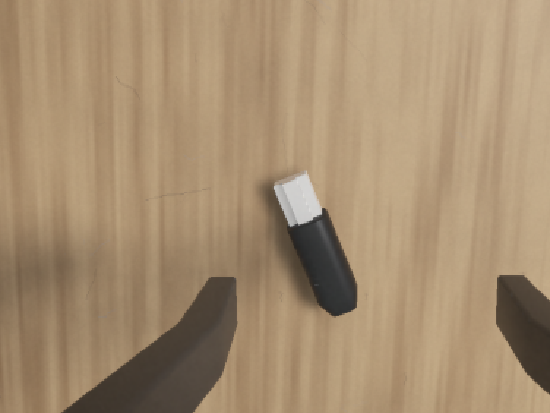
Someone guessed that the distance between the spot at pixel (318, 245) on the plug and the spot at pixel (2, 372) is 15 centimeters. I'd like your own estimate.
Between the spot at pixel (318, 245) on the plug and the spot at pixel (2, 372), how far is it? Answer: About 12.8 centimeters.
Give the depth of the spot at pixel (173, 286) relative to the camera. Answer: About 26.2 centimeters.
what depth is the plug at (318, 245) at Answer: About 24 centimeters.
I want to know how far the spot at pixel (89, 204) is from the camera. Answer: About 25.6 centimeters.
